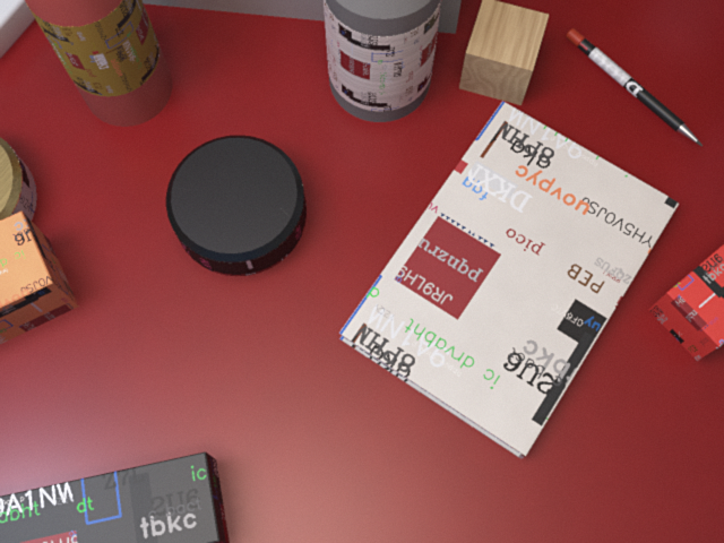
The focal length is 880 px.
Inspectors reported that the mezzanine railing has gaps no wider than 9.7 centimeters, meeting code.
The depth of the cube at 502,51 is 56 centimeters.
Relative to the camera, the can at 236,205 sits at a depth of 54 centimeters.
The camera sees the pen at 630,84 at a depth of 59 centimeters.
